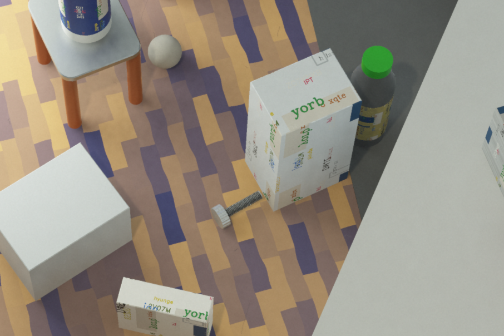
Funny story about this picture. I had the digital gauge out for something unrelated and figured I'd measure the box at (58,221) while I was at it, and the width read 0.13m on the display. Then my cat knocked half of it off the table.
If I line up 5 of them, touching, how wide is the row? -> 0.65m
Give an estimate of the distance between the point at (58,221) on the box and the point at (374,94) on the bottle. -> about 0.33m
